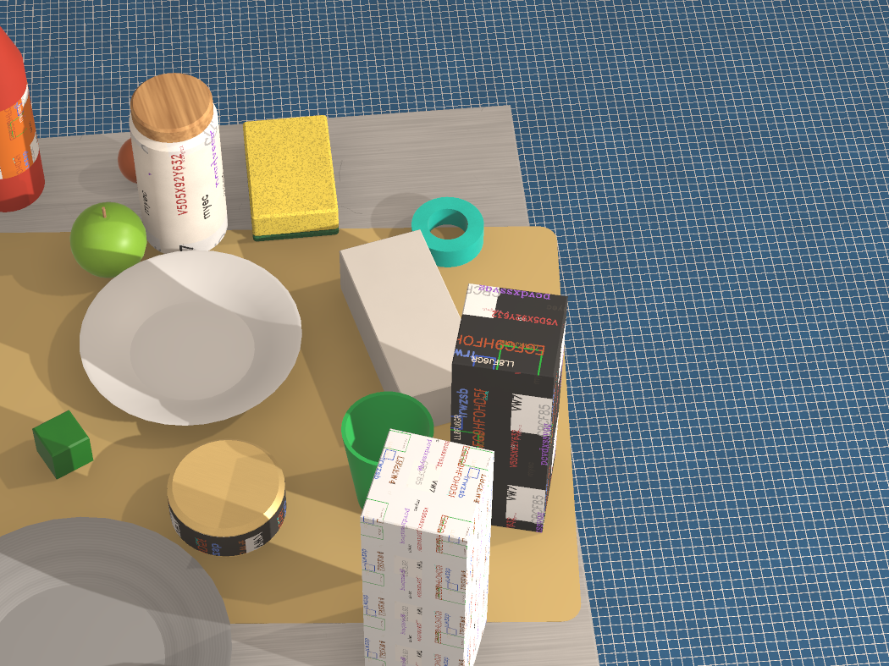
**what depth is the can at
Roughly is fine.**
Around 1.7 meters

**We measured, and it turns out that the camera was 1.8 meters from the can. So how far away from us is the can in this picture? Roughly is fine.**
1.8 meters

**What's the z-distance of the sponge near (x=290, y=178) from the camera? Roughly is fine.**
Around 2 meters

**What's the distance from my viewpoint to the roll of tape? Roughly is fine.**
Around 2 meters

